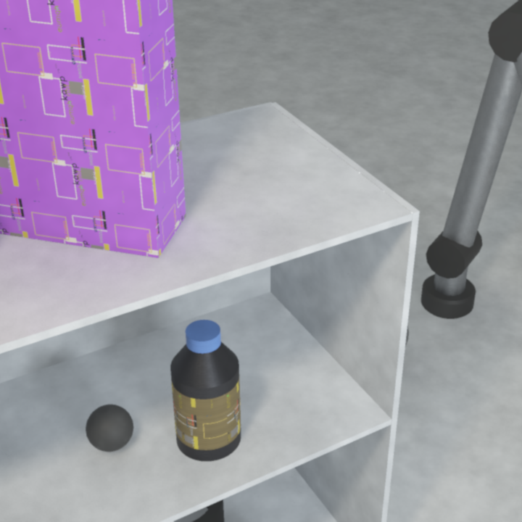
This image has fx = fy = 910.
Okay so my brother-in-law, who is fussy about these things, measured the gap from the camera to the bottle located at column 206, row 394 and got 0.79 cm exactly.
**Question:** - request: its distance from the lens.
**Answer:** That 0.79 cm doesn't fit this picture. I'd estimate 0.79 m.

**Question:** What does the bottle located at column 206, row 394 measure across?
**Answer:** The bottle located at column 206, row 394: about 0.06 m.

